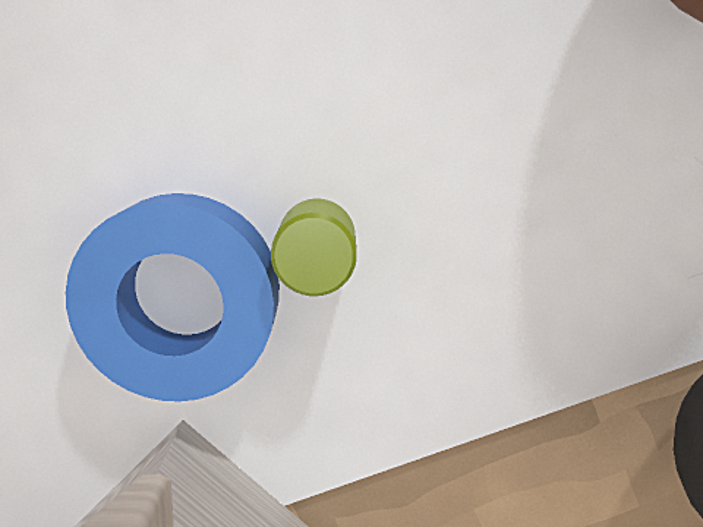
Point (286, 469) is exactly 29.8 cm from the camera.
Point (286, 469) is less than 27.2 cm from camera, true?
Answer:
No.
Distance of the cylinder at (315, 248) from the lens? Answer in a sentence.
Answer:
The depth is 23.7 cm.
